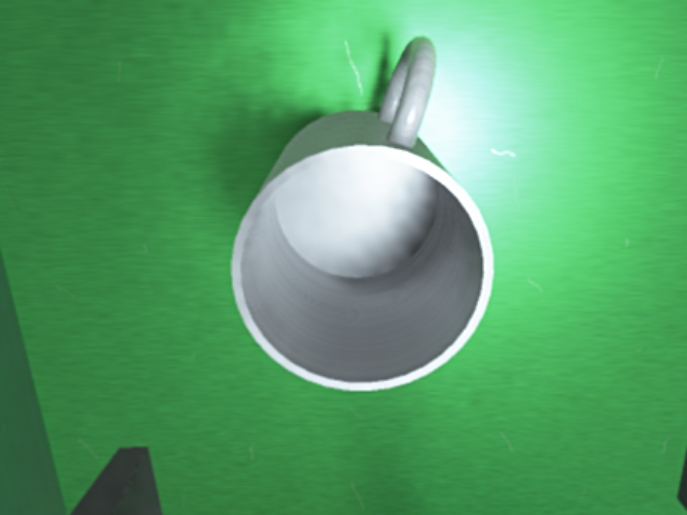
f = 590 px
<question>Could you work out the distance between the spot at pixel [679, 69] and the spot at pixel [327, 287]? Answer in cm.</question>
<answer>about 20 cm</answer>
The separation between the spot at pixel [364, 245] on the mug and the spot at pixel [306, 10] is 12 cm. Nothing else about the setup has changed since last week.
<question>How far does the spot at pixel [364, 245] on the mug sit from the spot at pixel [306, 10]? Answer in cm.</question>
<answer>12 cm</answer>
